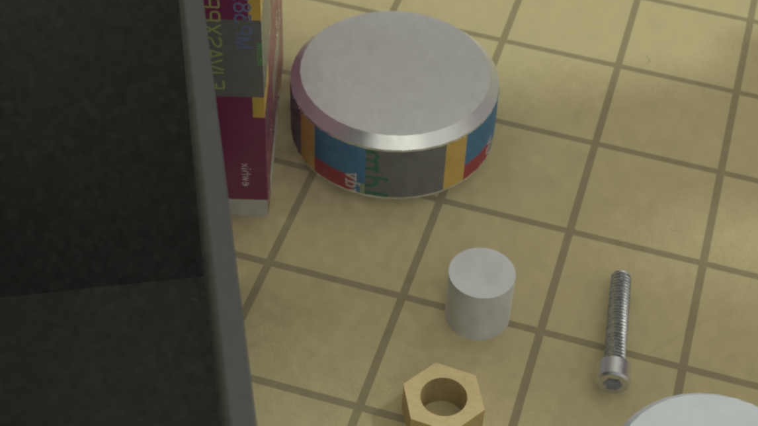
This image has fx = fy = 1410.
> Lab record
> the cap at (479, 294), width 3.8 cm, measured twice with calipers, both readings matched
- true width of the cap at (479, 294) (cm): 3.8
